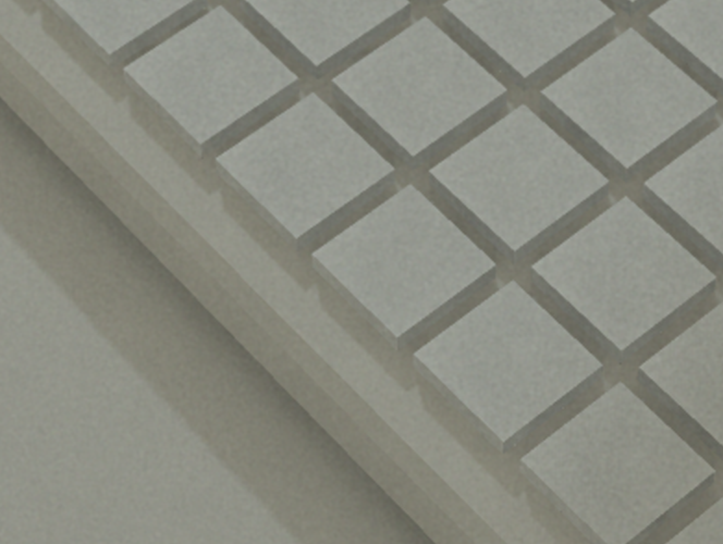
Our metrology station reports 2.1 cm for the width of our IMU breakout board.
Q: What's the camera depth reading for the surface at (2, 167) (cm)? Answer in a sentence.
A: I'd estimate 34.6 cm.
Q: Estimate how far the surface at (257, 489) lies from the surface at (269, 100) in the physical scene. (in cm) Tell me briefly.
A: Around 5 cm, point to point.
